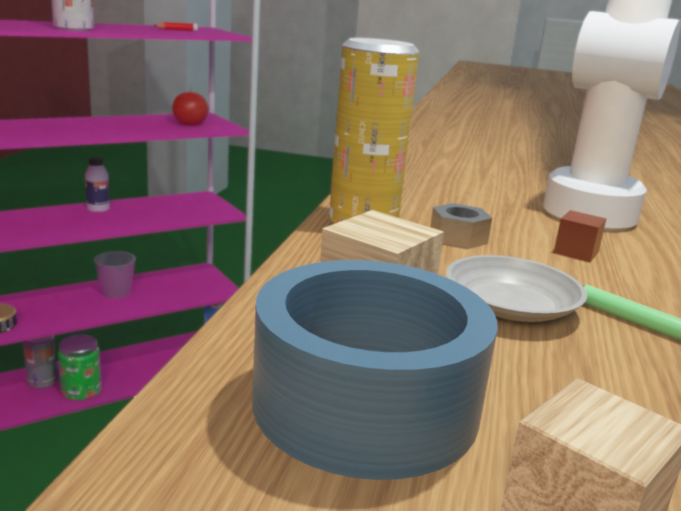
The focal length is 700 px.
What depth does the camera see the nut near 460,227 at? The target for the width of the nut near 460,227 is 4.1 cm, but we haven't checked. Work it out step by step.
True size ≈ 4.3 cm
Opposite edges: (431, 220), (489, 231)
Size in pixels = √((489 − 431)² + (231 − 220)²) = 59 px
Depth = focal length × true size / size in pixels = 700 × 4.3 / 59 = 51.0 cm
